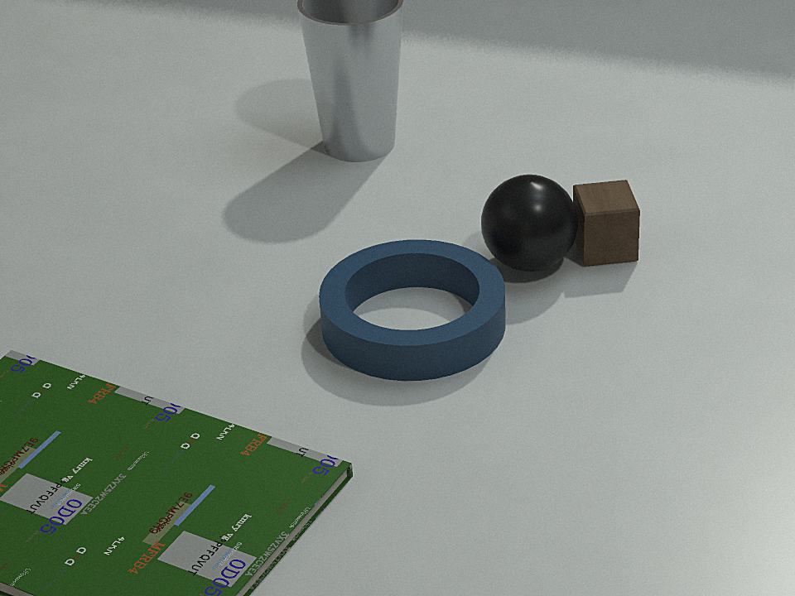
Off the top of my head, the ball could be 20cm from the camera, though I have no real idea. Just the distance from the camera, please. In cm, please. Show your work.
Physical span ≈ 5.5 cm
Opposite edges: (481, 223), (577, 223)
Apparent span = 577 - 481 = 96 px
Focal length ≈ 1860 px
Depth = focal length × physical span / apparent span = 1860 × 5.5 / 96 = 106.6 cm
